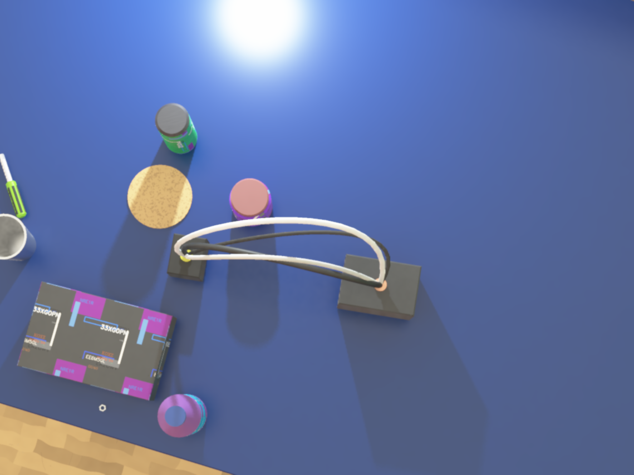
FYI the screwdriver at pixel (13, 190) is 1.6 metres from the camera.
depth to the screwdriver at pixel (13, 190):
1.6 metres
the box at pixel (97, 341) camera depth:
1.5 metres
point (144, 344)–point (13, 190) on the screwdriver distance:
0.3 metres
